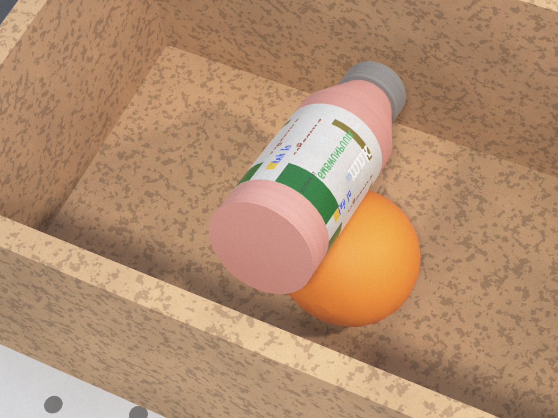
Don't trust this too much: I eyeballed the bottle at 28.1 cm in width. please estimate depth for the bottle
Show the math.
Physical size: about 4.4 cm
Edges: (269, 143), (359, 204)
Apparent size = sqrt((359 - 269)^2 + (204 - 143)^2) = 109 px
Focal length: about 1230 px
Distance = focal length * physical size / apparent size = 1230 * 4.4 / 109 = 49.7 cm
